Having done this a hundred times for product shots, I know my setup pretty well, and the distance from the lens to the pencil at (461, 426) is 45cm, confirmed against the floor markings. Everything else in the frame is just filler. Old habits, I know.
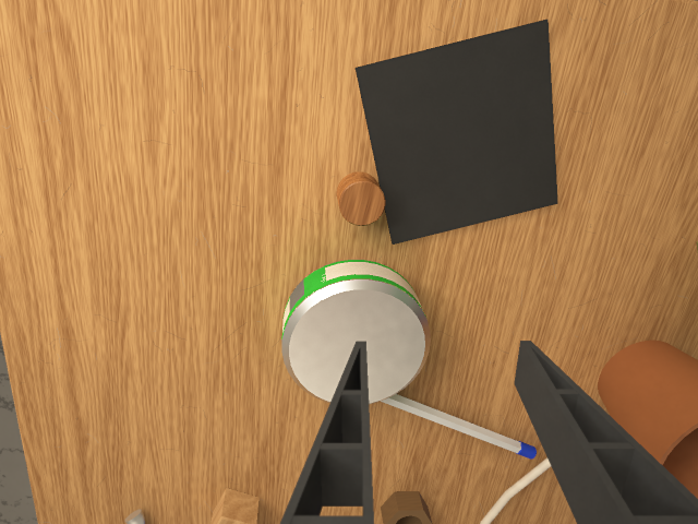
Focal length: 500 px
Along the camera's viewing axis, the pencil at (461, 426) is 45cm out.
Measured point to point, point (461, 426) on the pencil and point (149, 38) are 38.8cm apart.
